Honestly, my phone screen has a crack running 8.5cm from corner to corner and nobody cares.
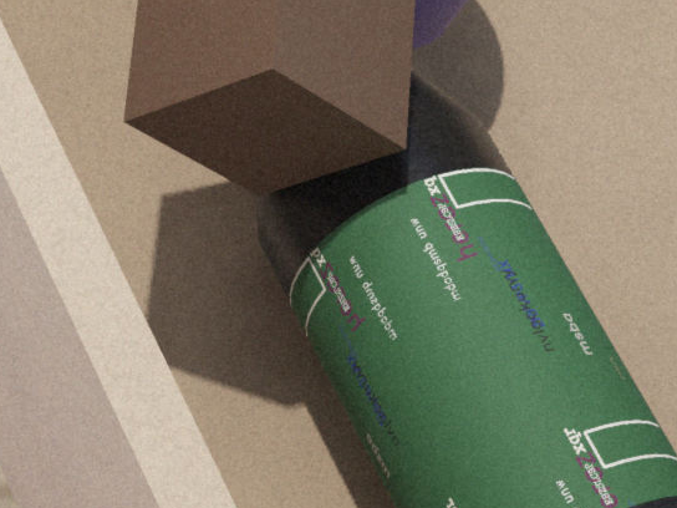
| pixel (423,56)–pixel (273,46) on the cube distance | 10.6cm |
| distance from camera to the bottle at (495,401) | 40.9cm |
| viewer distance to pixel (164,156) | 48.5cm |
